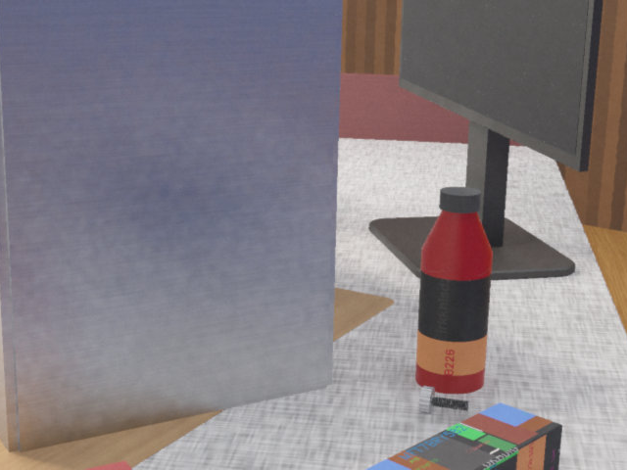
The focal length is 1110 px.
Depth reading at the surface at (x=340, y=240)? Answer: About 122.5 centimetres.
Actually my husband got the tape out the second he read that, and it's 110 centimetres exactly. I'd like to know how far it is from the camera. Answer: 110 centimetres.
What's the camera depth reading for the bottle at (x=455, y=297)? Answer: About 72.1 centimetres.
